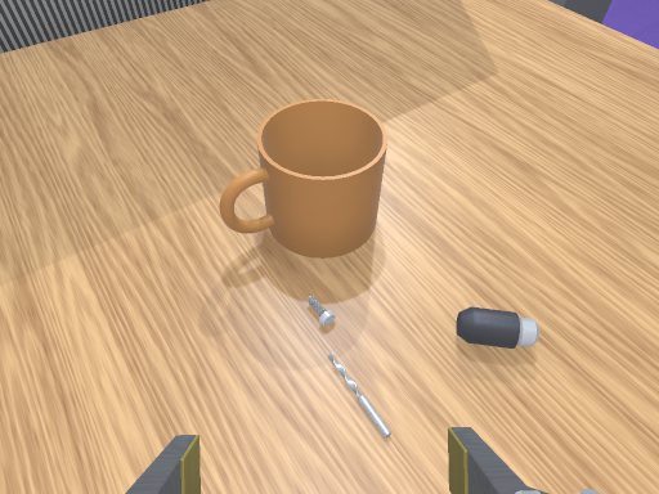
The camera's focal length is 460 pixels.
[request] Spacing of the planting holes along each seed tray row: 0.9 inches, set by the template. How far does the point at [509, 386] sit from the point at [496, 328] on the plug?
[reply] roughly 1.5 inches
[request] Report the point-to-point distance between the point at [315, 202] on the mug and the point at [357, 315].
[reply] approx 3.3 inches
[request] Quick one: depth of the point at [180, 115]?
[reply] Roughly 18.3 inches.
